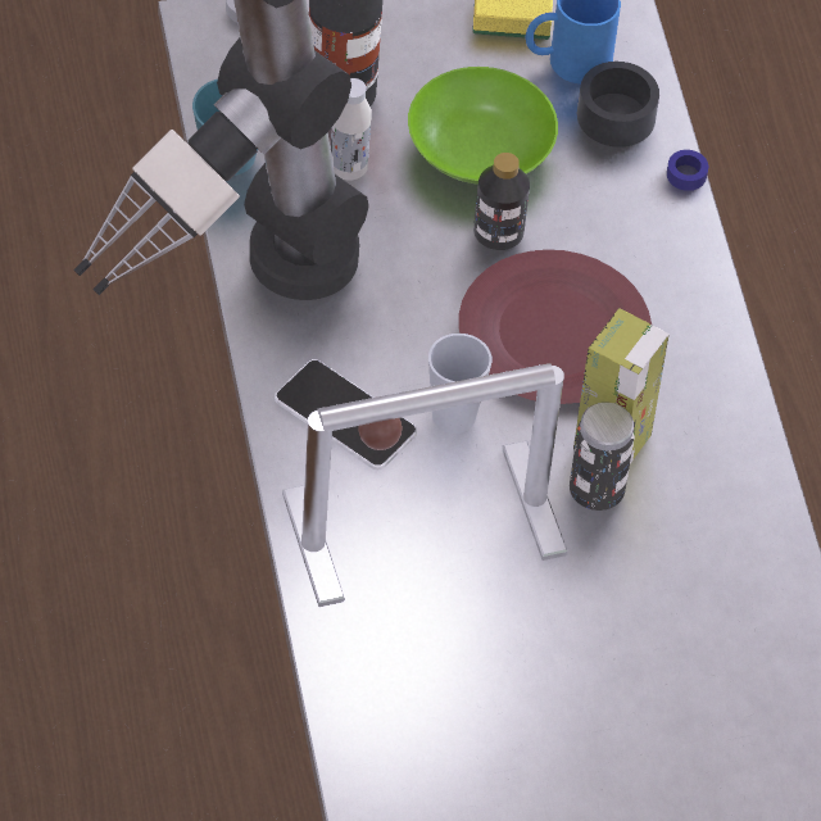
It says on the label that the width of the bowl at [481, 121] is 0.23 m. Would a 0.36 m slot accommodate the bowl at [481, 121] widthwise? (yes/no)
Yes.
